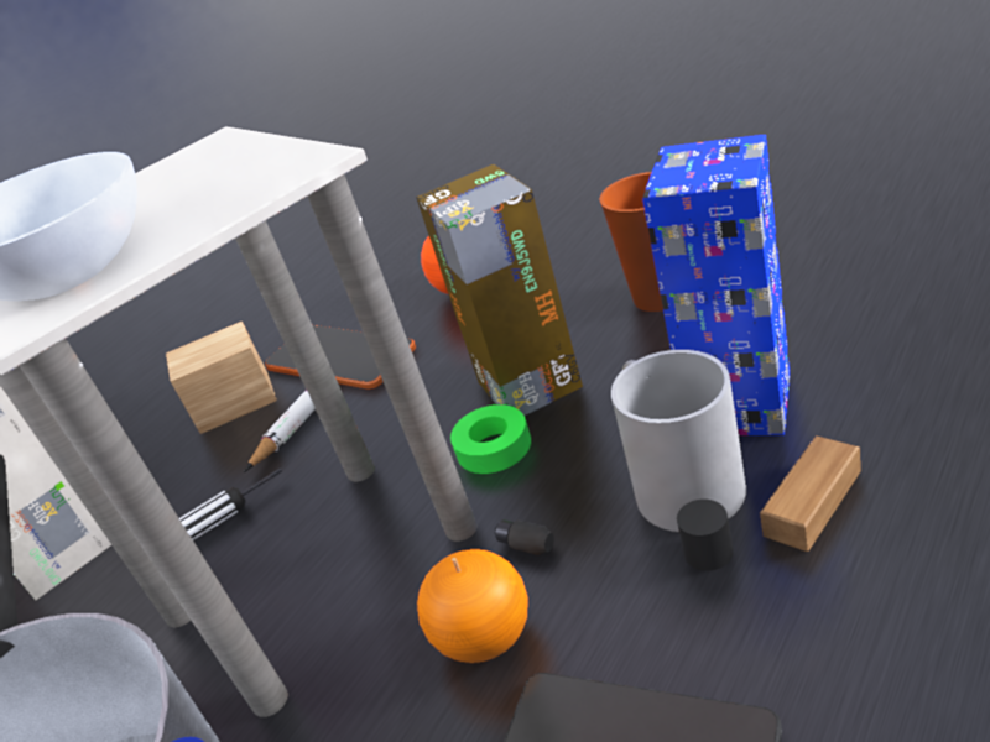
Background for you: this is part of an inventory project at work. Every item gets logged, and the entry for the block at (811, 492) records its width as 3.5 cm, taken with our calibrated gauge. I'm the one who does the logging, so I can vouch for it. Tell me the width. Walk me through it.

Real size ≈ 3.5 cm (as stated)
Answer: 3.5 cm
